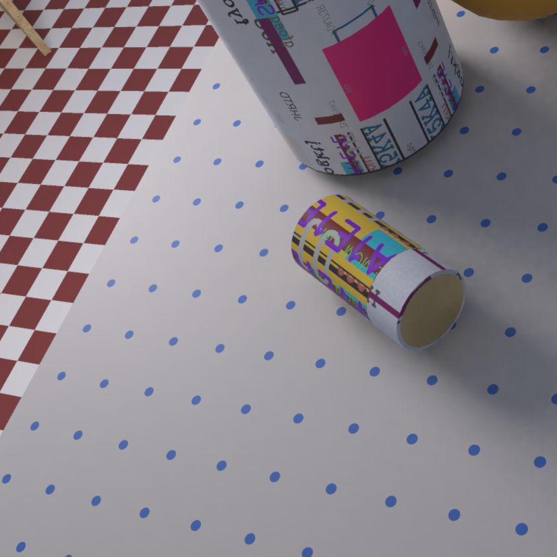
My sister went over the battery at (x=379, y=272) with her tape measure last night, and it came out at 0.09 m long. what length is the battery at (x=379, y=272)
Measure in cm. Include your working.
True size ≈ 9.0 cm (your figure)
So the length is 9.0 cm.
